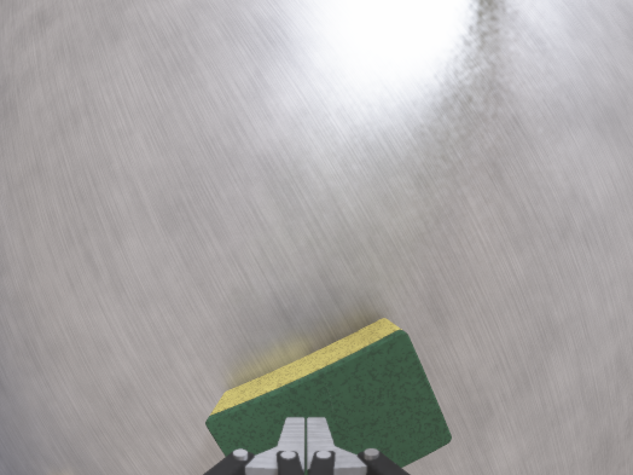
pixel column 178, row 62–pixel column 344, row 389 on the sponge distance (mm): 208
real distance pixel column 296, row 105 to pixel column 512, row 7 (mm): 197
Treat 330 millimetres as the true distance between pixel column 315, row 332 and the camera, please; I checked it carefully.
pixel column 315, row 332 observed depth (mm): 330
